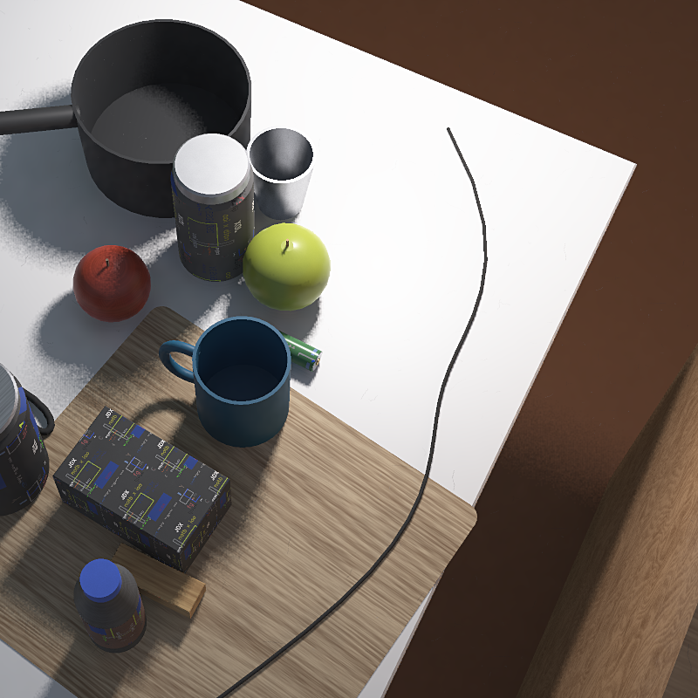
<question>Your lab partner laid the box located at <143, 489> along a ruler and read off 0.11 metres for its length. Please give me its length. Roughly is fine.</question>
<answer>0.11 metres end to end.</answer>
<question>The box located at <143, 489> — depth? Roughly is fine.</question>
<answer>That's 0.87 metres.</answer>
